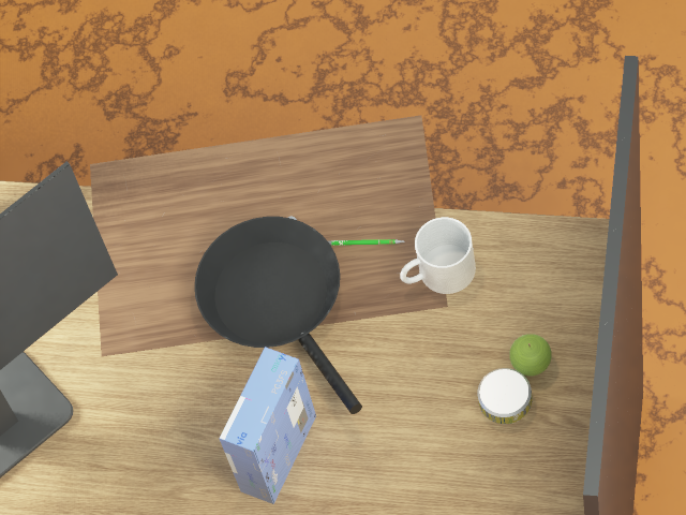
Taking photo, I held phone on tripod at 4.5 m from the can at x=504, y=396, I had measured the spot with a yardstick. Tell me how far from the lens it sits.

4.5 m

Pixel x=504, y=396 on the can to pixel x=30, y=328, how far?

Roughly 0.89 m

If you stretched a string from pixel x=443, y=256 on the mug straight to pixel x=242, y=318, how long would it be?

Roughly 0.41 m

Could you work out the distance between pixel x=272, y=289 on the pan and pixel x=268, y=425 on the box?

Roughly 0.46 m

